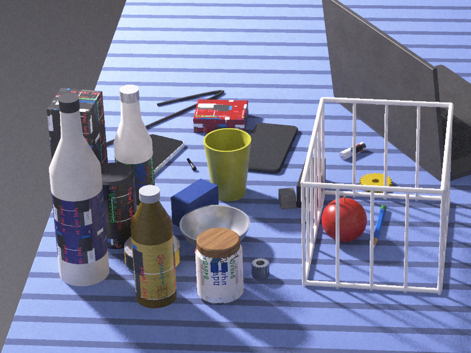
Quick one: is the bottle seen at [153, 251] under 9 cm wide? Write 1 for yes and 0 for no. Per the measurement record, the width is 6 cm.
1
